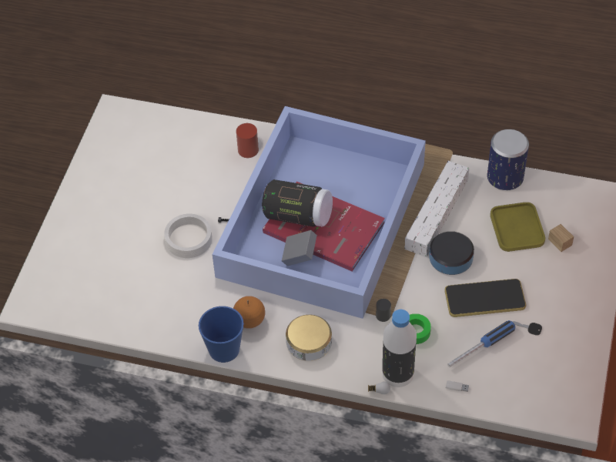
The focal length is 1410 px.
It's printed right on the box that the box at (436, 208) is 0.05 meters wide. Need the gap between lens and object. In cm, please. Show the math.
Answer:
Actual span = 5.0 cm (as stated)
Endpoints: (425, 202), (448, 214)
Span in pixels = √((448 - 425)² + (214 - 202)²) = 26 px
Distance = focal length · actual span / span in pixels = 1410 · 5.0 / 26 = 271.2 cm
